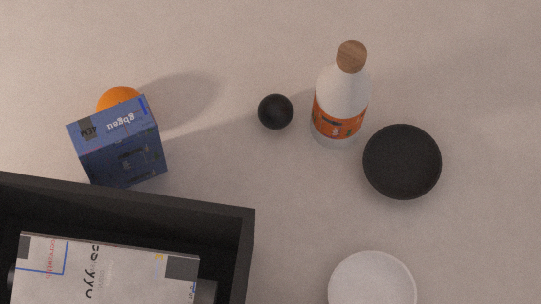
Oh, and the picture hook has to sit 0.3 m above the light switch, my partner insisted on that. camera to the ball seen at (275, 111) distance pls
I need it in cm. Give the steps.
Physical span ≈ 4.2 cm
Edge pixels: (262, 124), (288, 98)
Span in pixels = √((288 − 262)² + (124 − 98)²) = 37 px
Focal length ≈ 1160 px
Depth = focal length × physical span ÷ span in pixels = 1160 × 4.2 ÷ 37 = 131.7 cm
